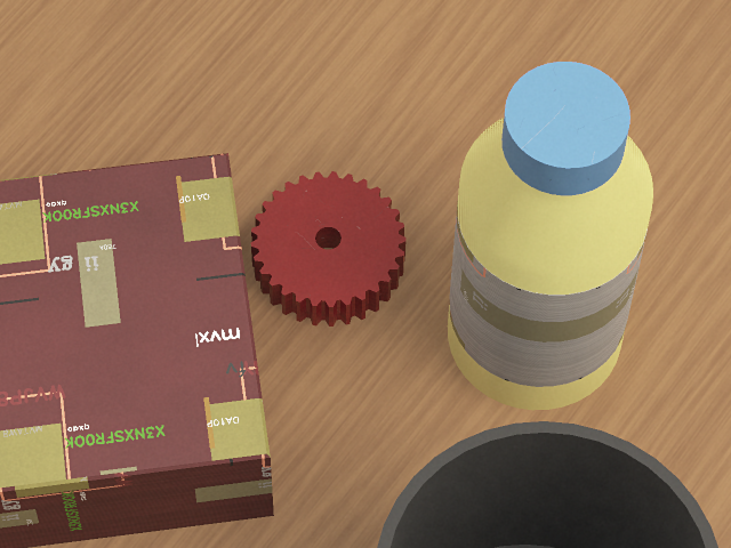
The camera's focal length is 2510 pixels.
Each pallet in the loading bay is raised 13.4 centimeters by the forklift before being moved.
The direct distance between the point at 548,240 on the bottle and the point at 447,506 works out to 7.1 centimeters.
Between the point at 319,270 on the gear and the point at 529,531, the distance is 9.6 centimeters.
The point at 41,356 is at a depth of 65 centimeters.
